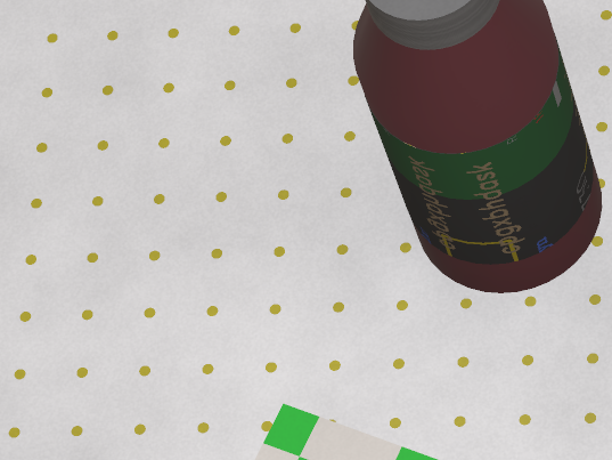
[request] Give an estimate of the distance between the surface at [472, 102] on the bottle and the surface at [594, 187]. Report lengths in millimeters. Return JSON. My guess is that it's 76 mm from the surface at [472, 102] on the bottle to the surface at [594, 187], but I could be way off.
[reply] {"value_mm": 78}
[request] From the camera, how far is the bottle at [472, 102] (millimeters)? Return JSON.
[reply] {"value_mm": 1139}
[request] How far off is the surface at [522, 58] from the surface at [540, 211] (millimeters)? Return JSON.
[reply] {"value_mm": 56}
